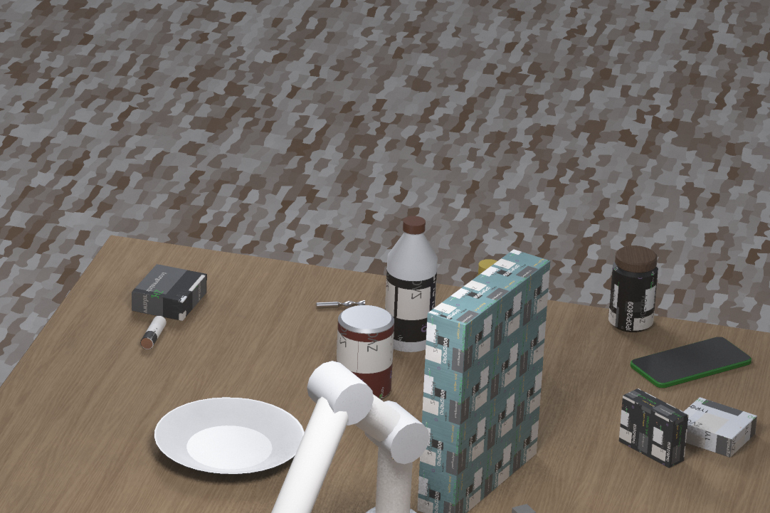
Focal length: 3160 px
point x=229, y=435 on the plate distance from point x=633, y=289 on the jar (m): 0.63
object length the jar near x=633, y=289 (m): 0.12
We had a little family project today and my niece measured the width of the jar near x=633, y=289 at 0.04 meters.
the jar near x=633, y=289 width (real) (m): 0.04
